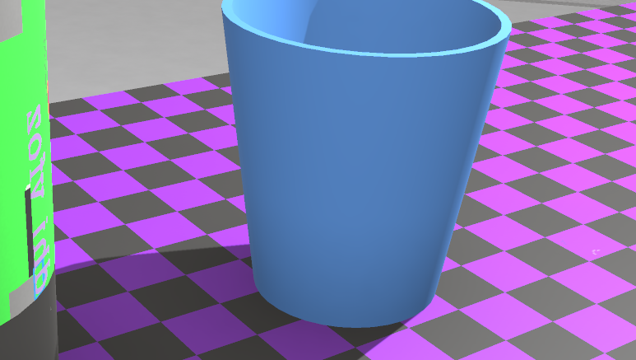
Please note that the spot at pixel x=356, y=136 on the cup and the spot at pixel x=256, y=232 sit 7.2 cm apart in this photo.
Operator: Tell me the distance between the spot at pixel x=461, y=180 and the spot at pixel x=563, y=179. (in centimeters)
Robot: 17.2 cm
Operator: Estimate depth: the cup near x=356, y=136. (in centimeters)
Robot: That's 38.6 cm.
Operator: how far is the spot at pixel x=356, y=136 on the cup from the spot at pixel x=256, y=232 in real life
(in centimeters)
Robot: 7.2 cm, going by the figure you gave.
